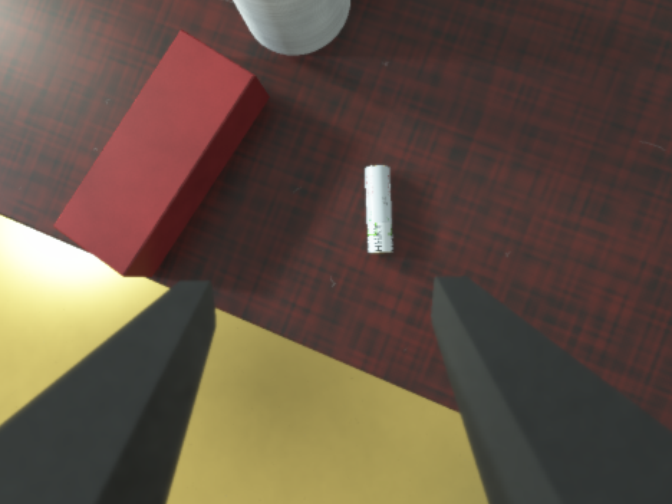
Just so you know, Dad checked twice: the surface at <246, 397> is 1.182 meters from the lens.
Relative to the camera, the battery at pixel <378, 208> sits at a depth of 0.28 meters.
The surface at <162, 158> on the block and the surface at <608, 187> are 0.252 meters apart.
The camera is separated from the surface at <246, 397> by 1.182 meters.
